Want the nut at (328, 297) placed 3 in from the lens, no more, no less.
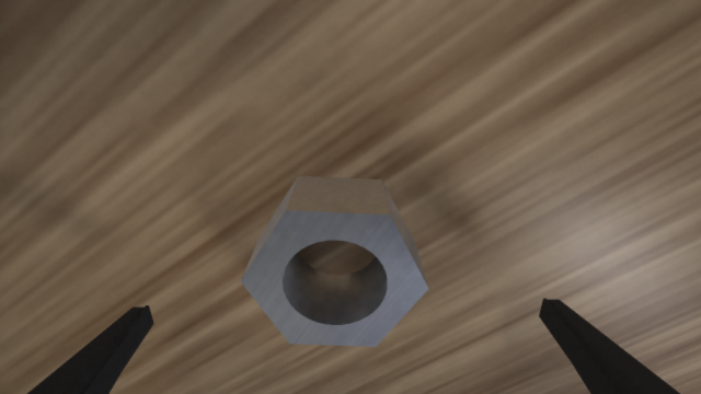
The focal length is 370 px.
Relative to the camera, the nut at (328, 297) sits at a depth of 4 in.
